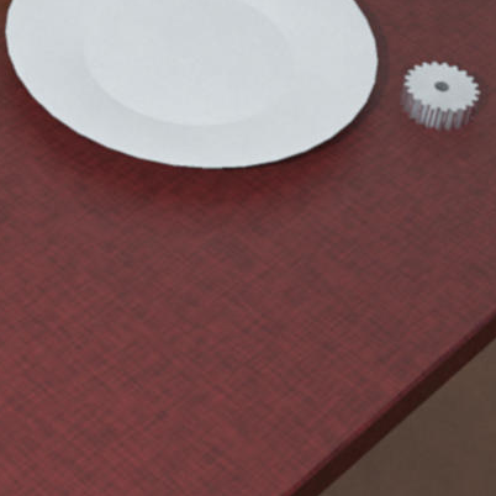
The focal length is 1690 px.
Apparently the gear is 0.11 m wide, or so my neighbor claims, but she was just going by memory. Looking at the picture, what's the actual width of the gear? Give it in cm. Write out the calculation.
Distance ≈ 95.0 cm
Edge pixels: (402, 87), (475, 105)
Apparent size = sqrt((475 - 402)^2 + (105 - 87)^2) = 75 px
True size = distance * apparent size / focal length = 95.0 * 75 / 1690 = 4.2 cm
